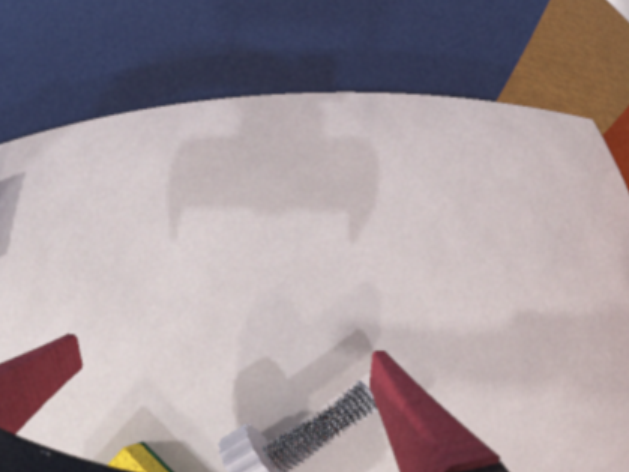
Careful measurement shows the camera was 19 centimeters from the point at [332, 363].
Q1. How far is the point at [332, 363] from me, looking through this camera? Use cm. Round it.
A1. 19

